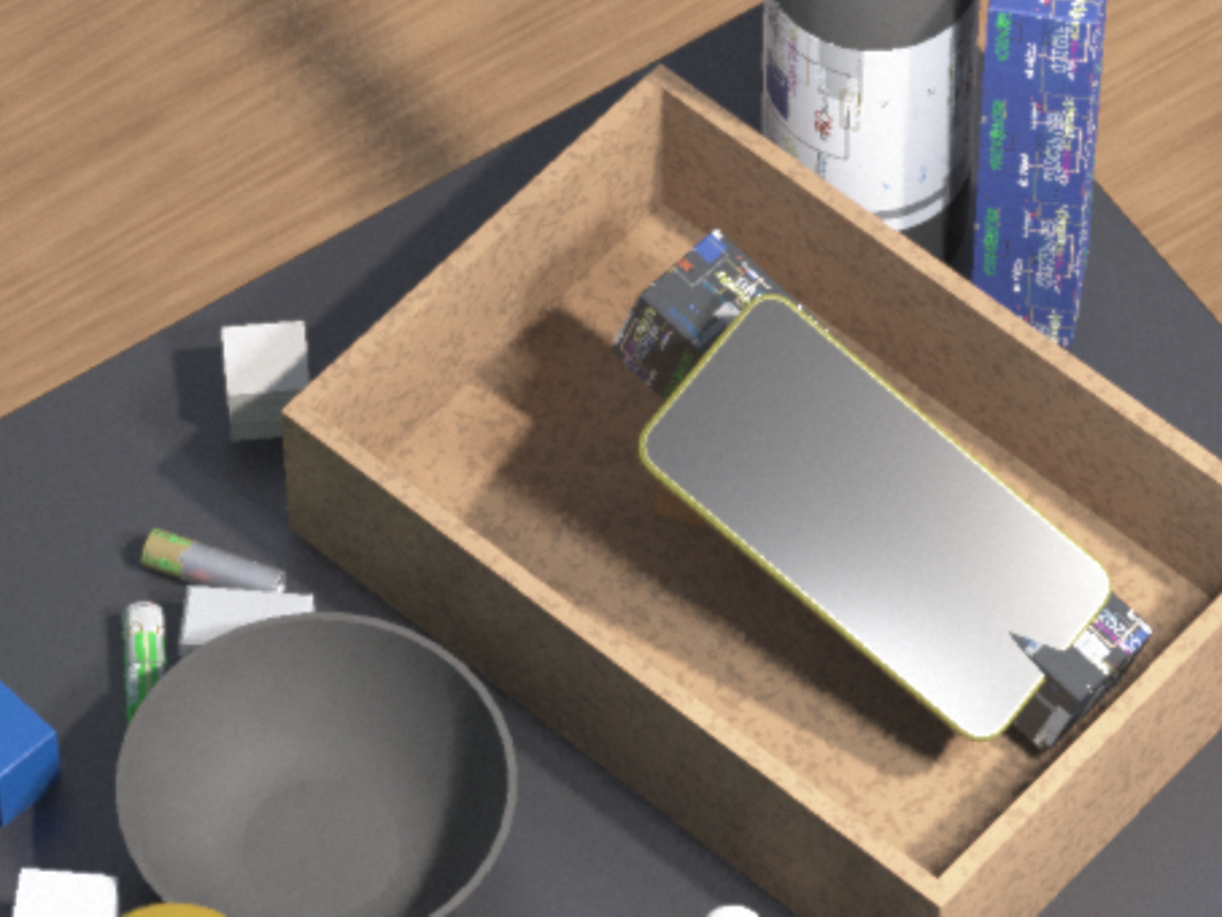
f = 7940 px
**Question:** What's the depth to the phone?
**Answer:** 2.72 m

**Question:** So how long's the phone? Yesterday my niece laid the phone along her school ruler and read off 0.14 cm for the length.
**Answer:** 0.14 cm can't be right. It looks like about 0.14 m.

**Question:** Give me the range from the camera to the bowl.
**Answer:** 2.76 m

